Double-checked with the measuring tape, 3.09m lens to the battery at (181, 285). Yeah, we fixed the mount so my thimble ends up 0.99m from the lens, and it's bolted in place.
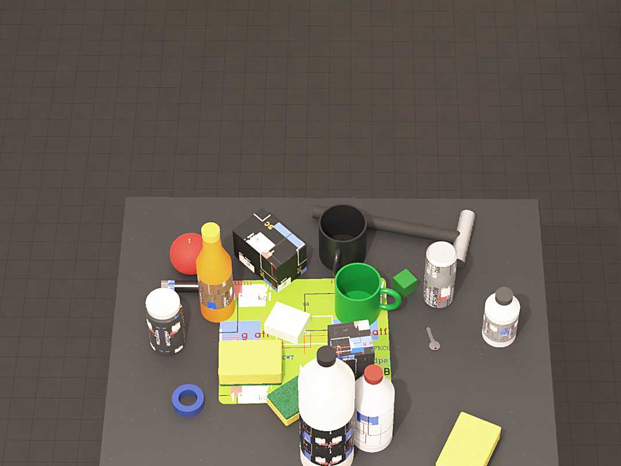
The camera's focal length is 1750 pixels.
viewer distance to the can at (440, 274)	2.99m
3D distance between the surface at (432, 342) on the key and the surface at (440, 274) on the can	0.13m
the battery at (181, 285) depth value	3.09m
